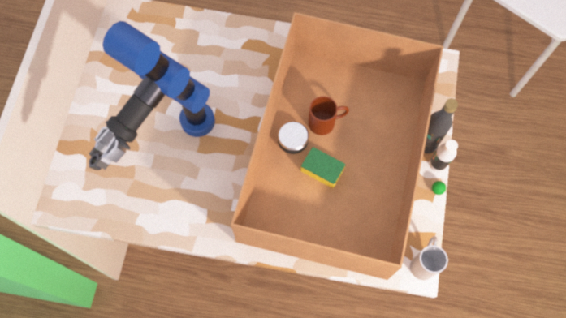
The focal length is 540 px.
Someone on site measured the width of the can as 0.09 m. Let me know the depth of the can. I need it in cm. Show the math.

True span = 9.0 cm (your figure)
Endpoints: (278, 137), (308, 137)
Span in pixels = 308 - 278 = 30 px
Depth = focal length × true span / span in pixels = 540 × 9.0 / 30 = 162.0 cm
